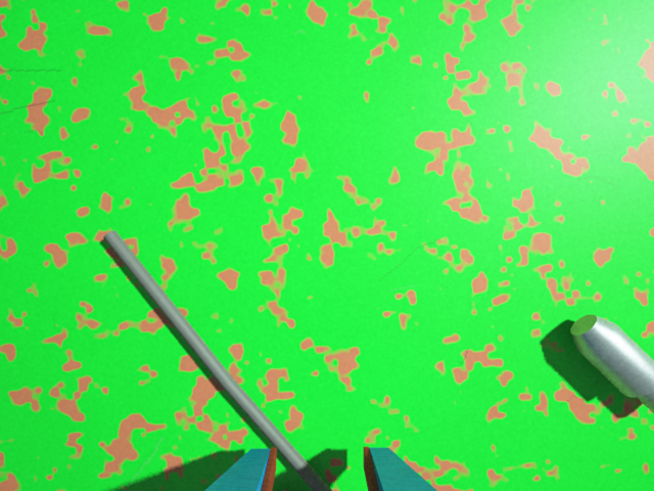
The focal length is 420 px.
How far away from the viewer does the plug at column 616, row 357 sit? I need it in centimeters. Approx. 14.6cm.
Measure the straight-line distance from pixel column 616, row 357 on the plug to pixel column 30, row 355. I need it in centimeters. Approx. 21.9cm.
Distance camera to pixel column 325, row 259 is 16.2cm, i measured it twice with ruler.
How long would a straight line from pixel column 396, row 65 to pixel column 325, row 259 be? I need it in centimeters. Approx. 8cm.
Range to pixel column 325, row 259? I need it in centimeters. 16.2cm.
